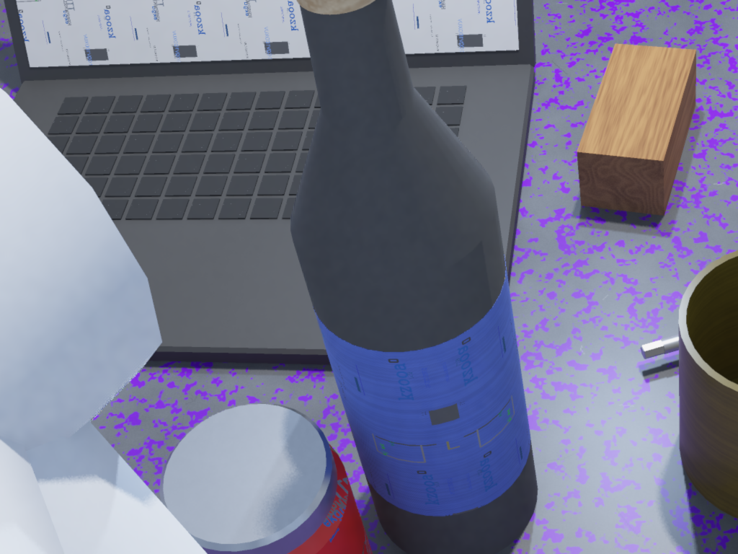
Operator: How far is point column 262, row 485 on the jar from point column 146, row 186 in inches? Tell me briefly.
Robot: Around 12.3 in.
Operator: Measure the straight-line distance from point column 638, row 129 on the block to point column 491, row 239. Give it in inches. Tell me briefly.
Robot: About 10.2 in, straight-line.
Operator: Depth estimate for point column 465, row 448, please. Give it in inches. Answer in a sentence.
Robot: I'd estimate 20.9 in.
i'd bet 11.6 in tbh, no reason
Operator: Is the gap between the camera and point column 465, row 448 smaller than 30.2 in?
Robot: Yep
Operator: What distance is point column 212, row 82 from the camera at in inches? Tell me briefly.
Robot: About 33.2 in from the camera.
